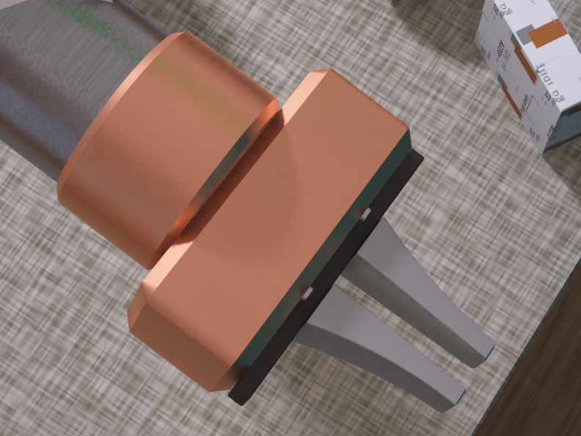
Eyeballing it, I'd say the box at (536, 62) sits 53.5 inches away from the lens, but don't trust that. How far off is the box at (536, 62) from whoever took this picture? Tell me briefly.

The camera sees the box at (536, 62) at a depth of 32.7 inches.

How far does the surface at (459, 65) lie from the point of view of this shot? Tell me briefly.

The depth of the surface at (459, 65) is 35.7 inches.

